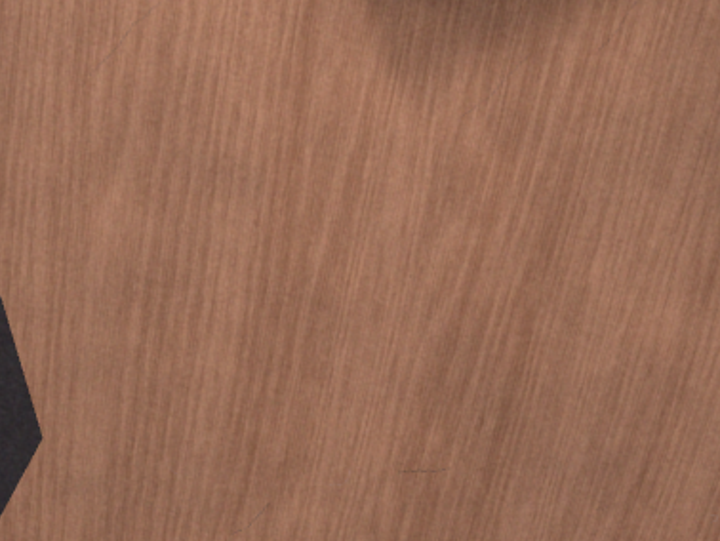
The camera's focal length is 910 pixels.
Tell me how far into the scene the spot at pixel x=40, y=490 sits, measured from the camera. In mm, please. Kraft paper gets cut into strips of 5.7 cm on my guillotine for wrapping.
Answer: approximately 256 millimeters
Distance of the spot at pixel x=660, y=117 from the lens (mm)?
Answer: approximately 209 millimeters
